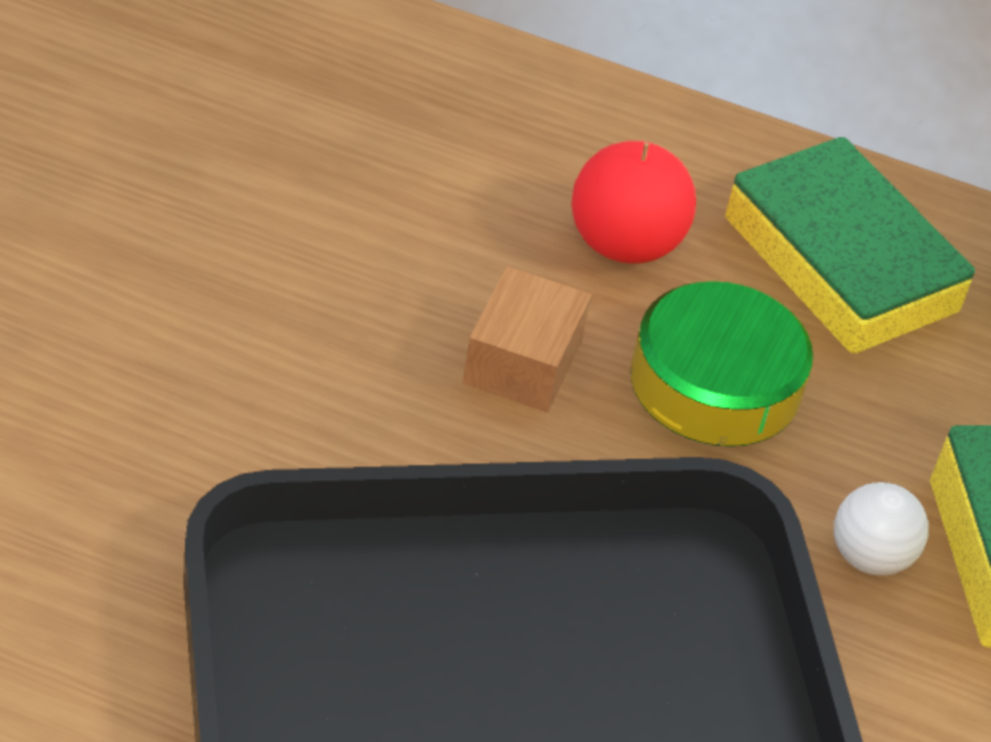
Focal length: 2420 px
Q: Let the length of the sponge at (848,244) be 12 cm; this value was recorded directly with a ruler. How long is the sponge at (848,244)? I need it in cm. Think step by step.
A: Physical size = 12.0 cm (as stated)
Answer: 12.0 cm
